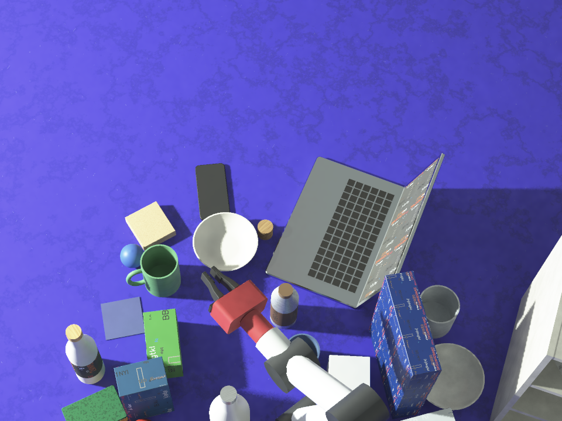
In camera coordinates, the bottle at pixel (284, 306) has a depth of 2 meters.
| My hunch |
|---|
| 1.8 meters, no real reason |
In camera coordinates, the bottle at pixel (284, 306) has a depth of 2 meters.
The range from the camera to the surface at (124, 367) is 1.9 meters.
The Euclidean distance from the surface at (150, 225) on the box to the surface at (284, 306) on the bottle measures 0.4 meters.
